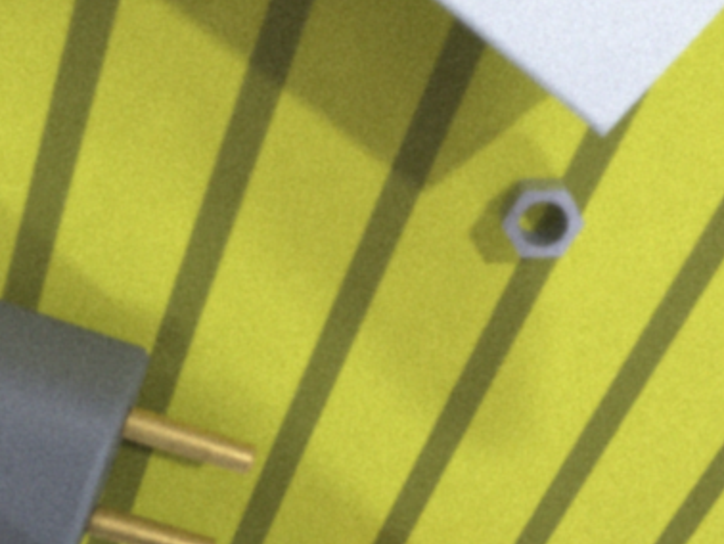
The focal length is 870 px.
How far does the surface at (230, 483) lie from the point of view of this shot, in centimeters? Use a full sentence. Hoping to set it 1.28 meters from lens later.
The camera is separated from the surface at (230, 483) by 14.3 cm.

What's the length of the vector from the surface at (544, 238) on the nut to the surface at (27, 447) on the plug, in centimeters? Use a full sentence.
A string stretched from the surface at (544, 238) on the nut to the surface at (27, 447) on the plug would measure 7.2 cm.

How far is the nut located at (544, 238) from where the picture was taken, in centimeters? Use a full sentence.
The distance between the lens and the nut located at (544, 238) is 11.9 cm.

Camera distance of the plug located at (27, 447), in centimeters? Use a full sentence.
The camera is separated from the plug located at (27, 447) by 11.3 cm.

